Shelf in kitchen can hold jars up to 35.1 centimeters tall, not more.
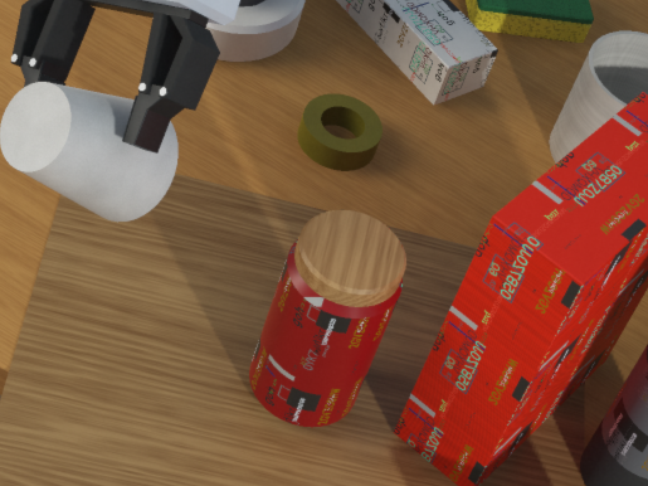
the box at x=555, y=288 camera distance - 95.2 centimeters
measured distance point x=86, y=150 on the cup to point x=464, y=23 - 43.5 centimeters
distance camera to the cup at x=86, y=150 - 97.2 centimeters
